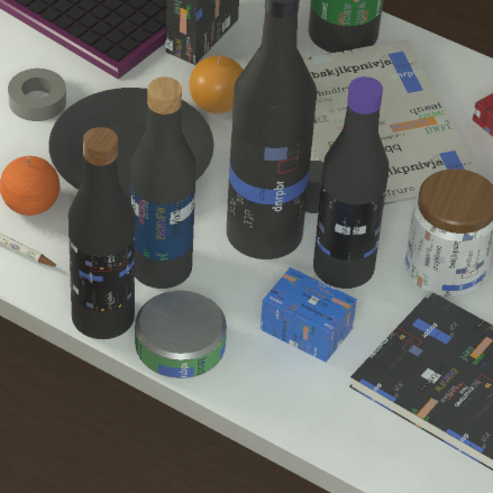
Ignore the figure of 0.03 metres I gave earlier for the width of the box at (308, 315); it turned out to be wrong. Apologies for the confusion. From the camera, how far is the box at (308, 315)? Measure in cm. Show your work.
True size ≈ 8.4 cm
Edge pixels: (267, 295), (348, 334)
Size in pixels = sqrt((348 - 267)^2 + (334 - 295)^2) = 90 px
Focal length ≈ 1990 px
Depth = focal length * true size / size in pixels = 1990 * 8.4 / 90 = 185.7 cm
